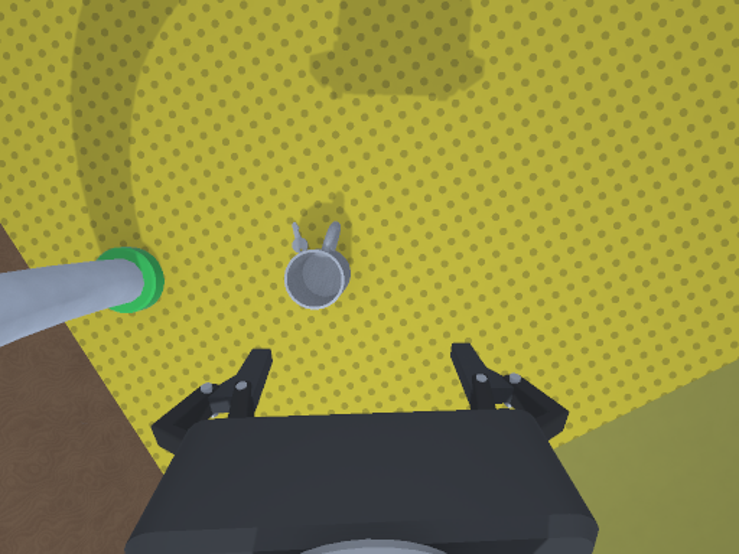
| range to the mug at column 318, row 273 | 449 mm |
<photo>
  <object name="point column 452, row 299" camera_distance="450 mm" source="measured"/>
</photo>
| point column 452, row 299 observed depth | 450 mm |
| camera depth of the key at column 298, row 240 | 446 mm |
